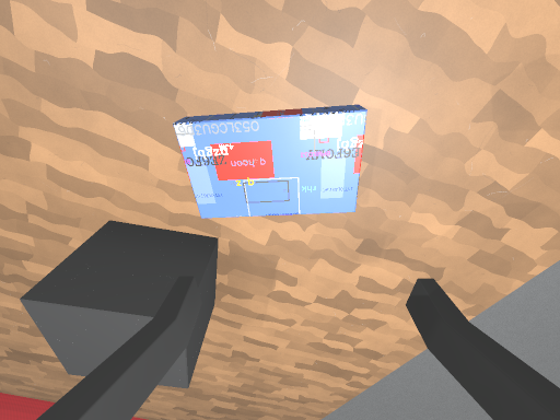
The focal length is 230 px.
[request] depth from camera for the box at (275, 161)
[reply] It's about 150 mm away.
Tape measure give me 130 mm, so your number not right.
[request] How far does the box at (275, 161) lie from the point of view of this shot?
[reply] From what you told me, 130 mm.
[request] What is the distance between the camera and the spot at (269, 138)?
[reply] Depth: 123 mm.
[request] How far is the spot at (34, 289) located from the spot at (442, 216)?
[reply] Straight line: 253 mm.
